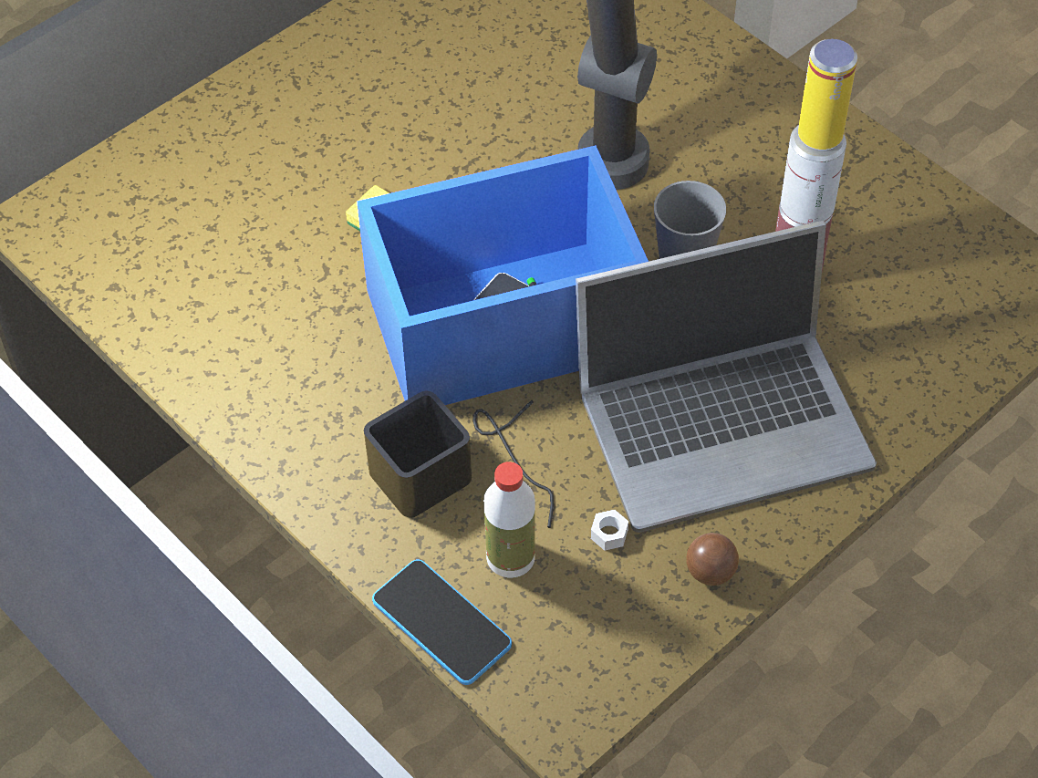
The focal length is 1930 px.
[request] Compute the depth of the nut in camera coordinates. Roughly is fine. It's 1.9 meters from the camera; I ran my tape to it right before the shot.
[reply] 1.9 meters
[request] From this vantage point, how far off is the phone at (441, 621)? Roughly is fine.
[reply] About 1.8 meters
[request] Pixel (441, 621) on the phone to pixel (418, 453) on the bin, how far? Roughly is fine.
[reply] About 0.2 meters
